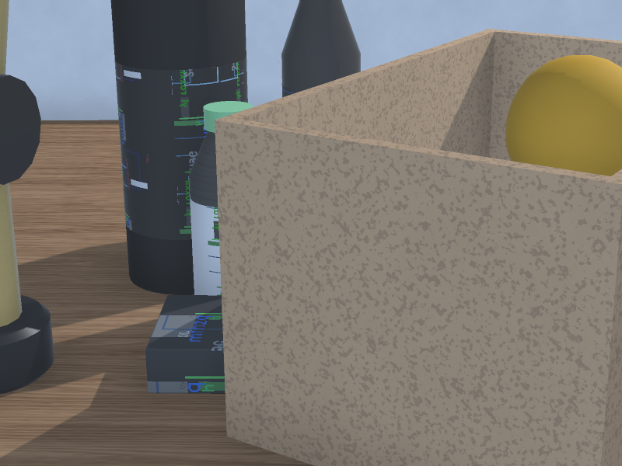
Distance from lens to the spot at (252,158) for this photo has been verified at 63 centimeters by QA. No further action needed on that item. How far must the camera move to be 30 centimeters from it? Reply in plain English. Going by the figure you gave, it's 33 centimeters.
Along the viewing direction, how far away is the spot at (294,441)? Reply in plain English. In camera coordinates, the spot at (294,441) has a depth of 67.2 centimeters.
